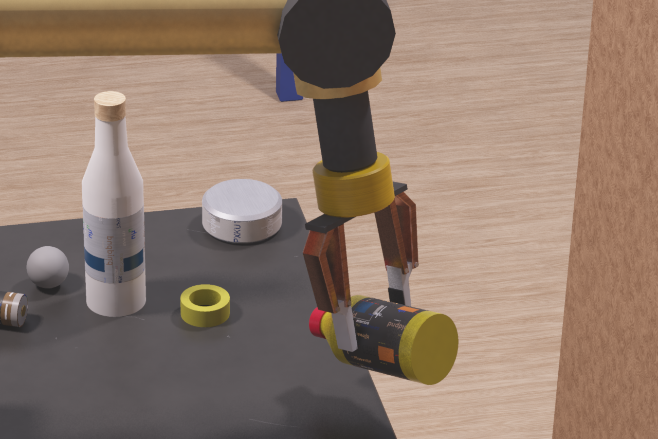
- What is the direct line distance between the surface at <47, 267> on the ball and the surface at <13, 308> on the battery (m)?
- 0.07 m
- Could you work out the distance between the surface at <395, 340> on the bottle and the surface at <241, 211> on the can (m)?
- 0.38 m
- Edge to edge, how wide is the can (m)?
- 0.08 m
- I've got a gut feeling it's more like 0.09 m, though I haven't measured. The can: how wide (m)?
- 0.08 m
